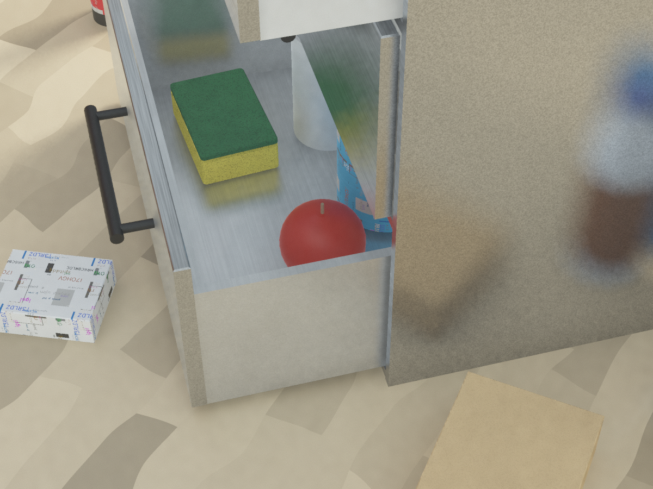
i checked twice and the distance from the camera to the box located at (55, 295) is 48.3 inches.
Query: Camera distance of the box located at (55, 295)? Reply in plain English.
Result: From what you told me, 48.3 inches.
